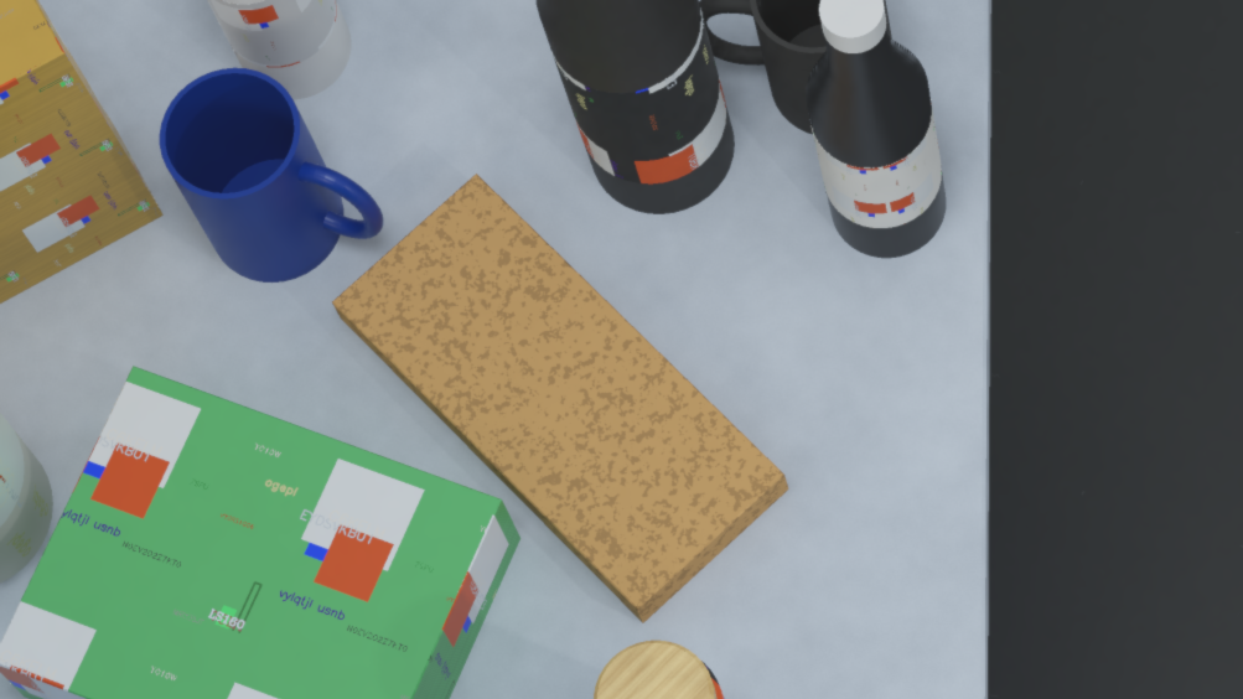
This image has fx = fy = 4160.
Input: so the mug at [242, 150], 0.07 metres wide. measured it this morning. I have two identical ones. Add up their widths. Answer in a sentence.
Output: That comes to 0.14 metres.
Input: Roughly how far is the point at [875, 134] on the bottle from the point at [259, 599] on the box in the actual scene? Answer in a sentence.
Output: I get 0.37 metres.
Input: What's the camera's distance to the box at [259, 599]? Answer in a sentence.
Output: The camera is 2.01 metres from the box at [259, 599].
